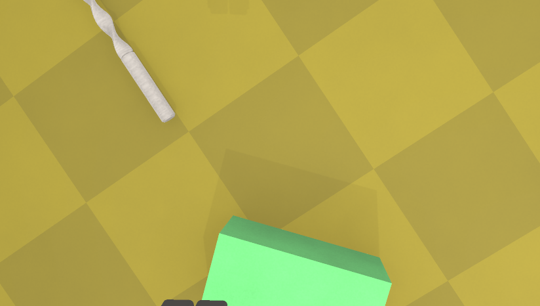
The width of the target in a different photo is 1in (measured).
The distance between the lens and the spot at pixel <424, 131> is 7.6in.
